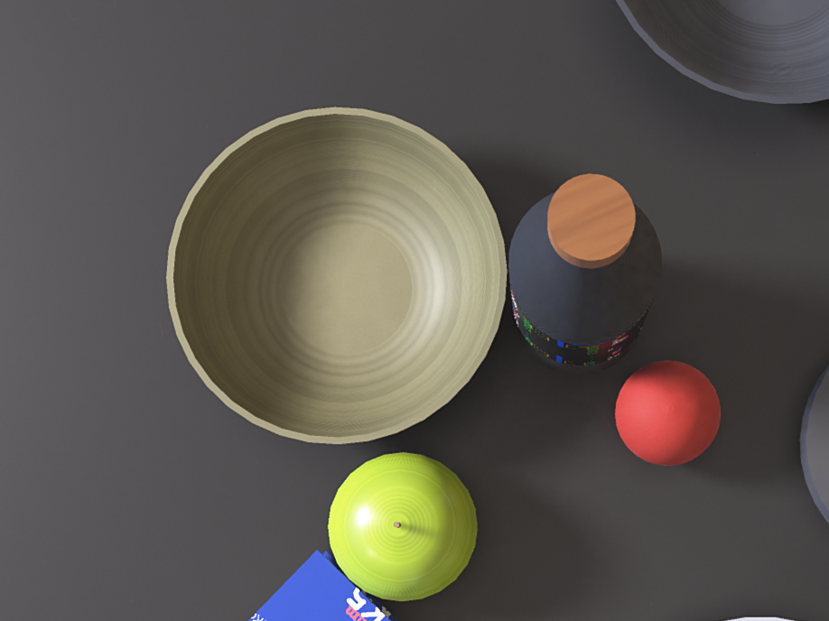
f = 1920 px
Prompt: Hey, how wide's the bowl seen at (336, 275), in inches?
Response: 5.8 inches.

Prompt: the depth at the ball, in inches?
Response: 32.8 inches.

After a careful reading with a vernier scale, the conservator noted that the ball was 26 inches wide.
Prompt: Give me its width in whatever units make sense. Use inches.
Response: 26 inches can't be right. It looks like about 1.8 inches.

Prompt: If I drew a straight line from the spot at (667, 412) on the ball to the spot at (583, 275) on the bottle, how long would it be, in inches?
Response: 6.3 inches.

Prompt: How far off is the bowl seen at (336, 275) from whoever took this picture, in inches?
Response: 34.7 inches.

